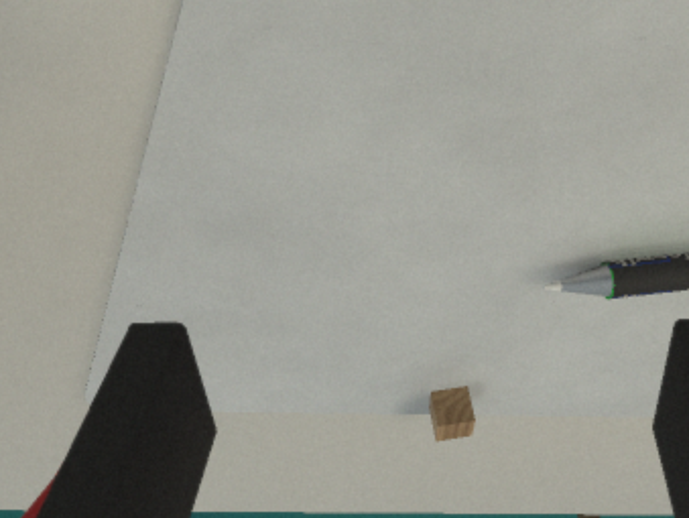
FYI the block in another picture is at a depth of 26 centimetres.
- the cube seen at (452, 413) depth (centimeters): 38.9
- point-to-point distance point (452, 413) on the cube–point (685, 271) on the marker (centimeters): 13.8
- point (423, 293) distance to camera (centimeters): 32.1
